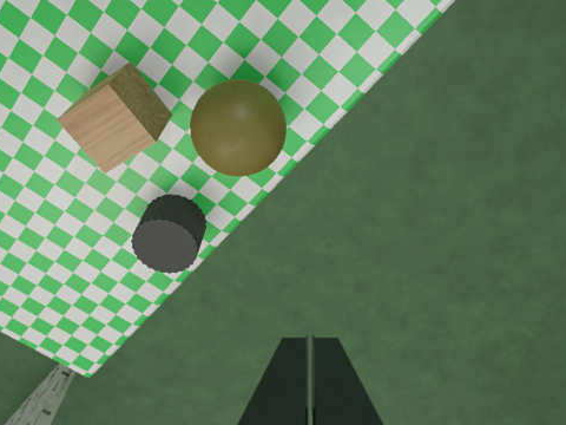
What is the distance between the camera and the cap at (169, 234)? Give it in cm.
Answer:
27.7
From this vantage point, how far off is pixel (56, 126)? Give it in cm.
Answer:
27.6
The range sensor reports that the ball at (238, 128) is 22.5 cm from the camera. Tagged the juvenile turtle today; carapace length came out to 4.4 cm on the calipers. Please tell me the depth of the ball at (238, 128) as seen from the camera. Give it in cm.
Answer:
22.5
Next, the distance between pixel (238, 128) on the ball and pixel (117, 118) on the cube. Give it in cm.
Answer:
5.5
